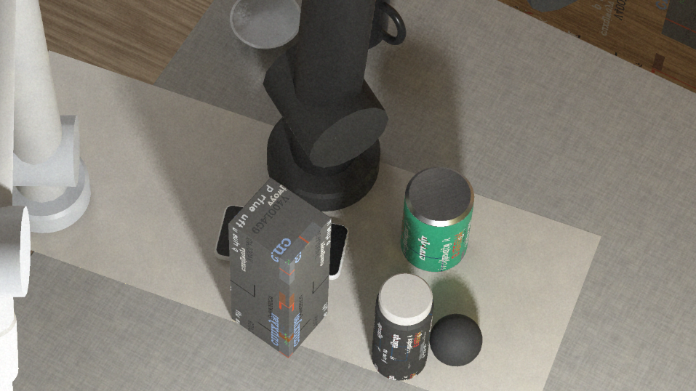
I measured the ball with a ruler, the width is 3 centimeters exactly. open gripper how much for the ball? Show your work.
True size ≈ 3.0 cm (from the question)
No estimate is needed, so the answer is 3.0 cm.
